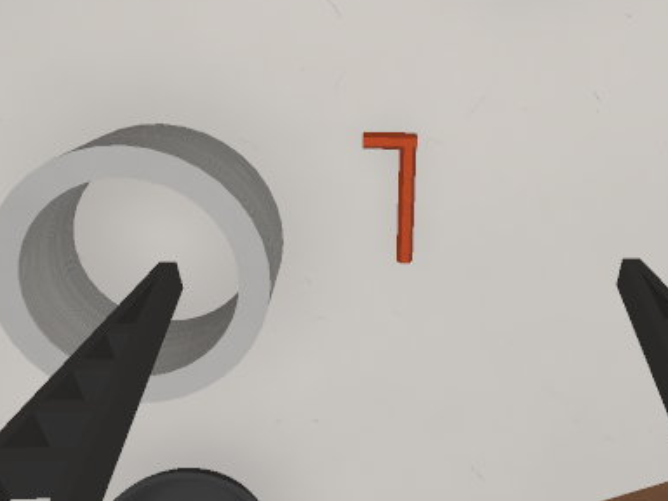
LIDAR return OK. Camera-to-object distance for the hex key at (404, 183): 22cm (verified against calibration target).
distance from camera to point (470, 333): 24cm
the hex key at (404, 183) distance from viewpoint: 22cm
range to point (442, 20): 21cm
